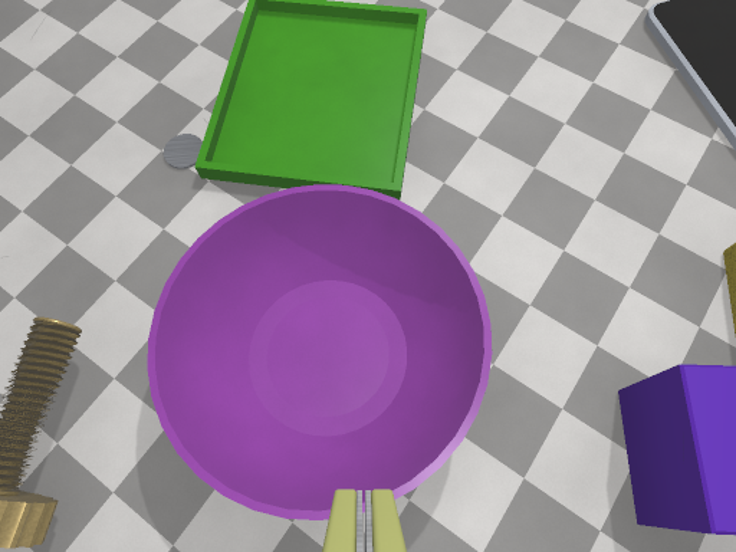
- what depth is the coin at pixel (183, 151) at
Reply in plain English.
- About 28.7 centimeters from the camera.
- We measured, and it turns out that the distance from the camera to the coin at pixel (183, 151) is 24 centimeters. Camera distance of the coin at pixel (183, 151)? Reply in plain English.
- It's 24 centimeters away.
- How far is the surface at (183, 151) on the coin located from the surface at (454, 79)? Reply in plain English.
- Straight line: 13.3 centimeters.
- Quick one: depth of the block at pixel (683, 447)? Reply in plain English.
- 15.2 centimeters.
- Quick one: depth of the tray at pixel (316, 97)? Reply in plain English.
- 24.9 centimeters from the camera.
